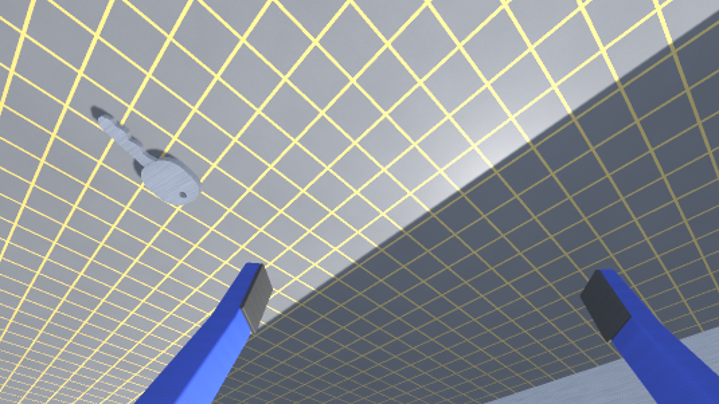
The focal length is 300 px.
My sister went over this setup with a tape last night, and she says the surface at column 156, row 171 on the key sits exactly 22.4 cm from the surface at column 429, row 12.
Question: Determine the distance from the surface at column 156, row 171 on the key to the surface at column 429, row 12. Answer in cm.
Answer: 22.4

